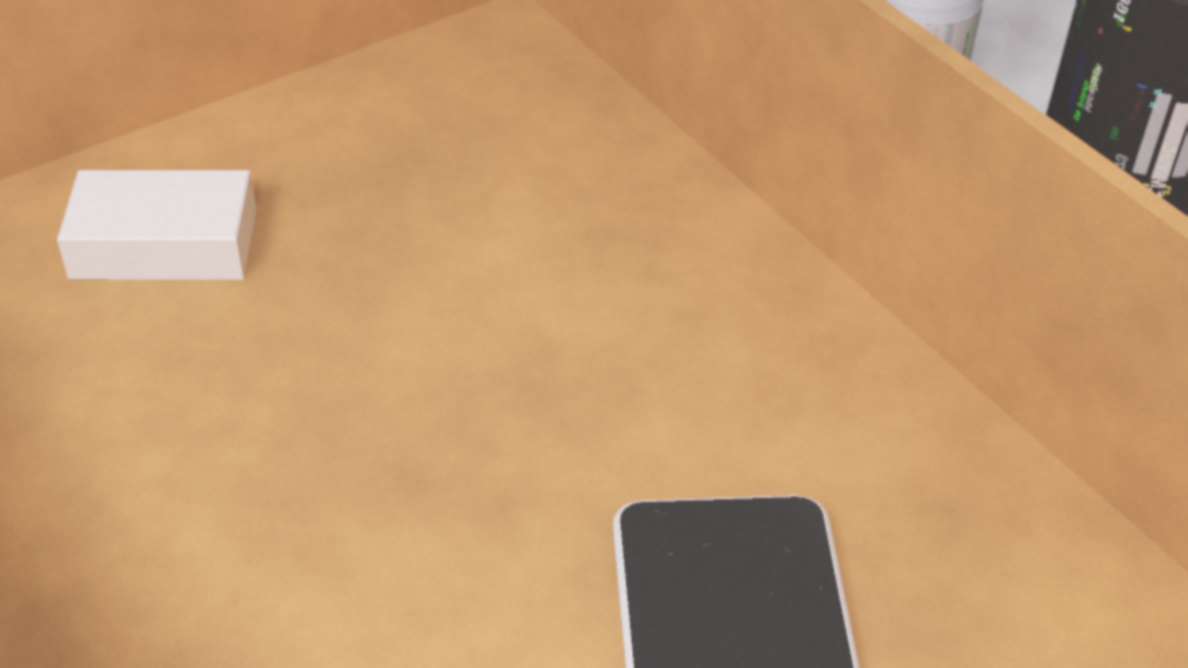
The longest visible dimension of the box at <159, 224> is 7.6 centimetres.
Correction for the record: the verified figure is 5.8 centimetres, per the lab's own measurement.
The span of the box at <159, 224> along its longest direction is 5.8 centimetres.
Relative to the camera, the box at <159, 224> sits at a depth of 51.8 centimetres.
